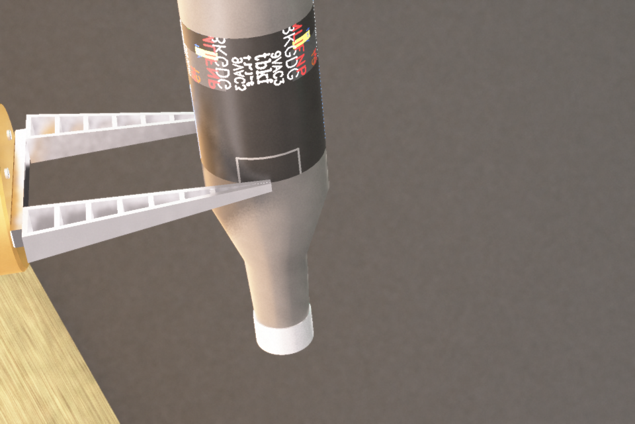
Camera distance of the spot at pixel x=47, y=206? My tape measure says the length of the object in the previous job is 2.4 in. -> 25 in
